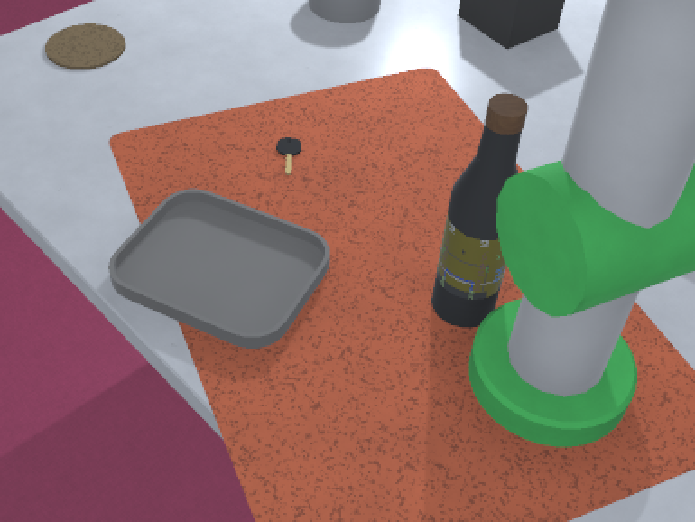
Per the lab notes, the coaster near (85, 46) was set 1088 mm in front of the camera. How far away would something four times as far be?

That comes to 4352 mm.

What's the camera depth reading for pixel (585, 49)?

It's 1149 mm away.

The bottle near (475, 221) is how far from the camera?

The camera is 716 mm from the bottle near (475, 221).

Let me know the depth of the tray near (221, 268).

Depth: 843 mm.

